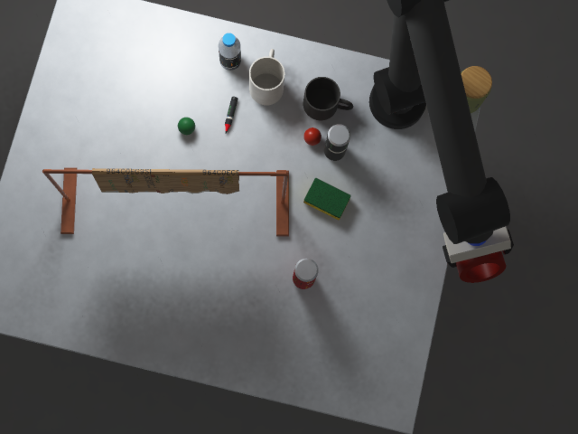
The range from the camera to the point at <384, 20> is 3.14 m.
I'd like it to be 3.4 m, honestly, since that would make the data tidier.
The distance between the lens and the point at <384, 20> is 3.14 m.
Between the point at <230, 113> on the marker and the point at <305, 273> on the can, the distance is 0.46 m.
